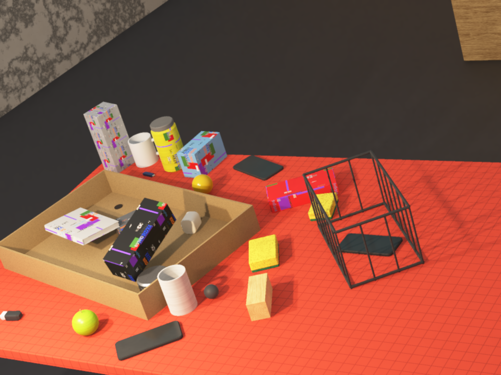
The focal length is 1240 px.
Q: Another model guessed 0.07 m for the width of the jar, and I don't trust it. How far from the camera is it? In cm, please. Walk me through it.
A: Actual size ≈ 7.2 cm
Opposite edges: (156, 148), (180, 140)
Apparent size = √((180 − 156)² + (148 − 140)²) = 25 px
Distance = focal length × actual size / apparent size = 1240 × 7.2 / 25 = 357.1 cm
